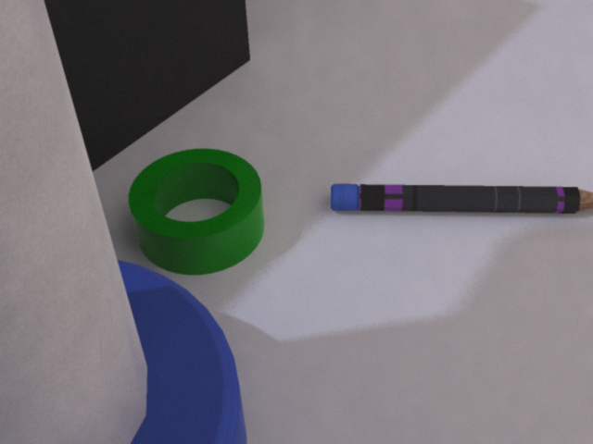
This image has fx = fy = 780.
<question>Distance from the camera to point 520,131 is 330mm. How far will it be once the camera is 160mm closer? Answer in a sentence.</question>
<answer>That would be 170mm.</answer>
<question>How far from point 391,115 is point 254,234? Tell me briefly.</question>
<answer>Straight line: 97mm.</answer>
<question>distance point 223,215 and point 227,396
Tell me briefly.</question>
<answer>84mm</answer>
